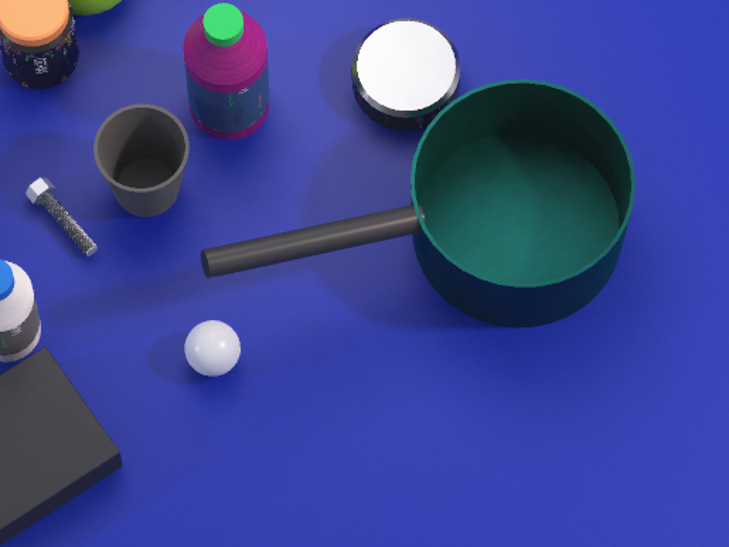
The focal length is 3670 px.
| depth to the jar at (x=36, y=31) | 9.3 feet |
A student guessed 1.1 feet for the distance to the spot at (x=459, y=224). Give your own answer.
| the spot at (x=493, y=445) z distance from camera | 9.2 feet |
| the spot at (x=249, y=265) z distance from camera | 9 feet |
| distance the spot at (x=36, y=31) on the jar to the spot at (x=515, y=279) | 1.4 feet |
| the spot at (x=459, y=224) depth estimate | 9.4 feet |
